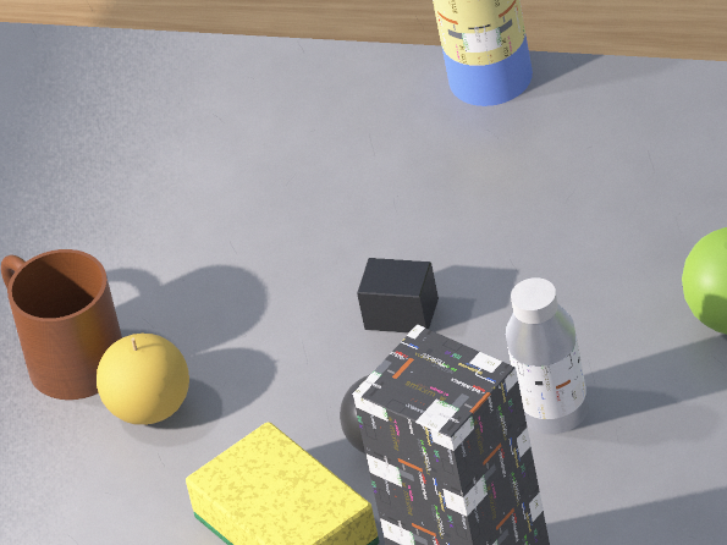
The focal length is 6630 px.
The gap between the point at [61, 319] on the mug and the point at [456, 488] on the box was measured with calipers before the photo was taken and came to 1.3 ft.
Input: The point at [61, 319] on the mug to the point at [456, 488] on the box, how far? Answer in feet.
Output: 1.3 ft.
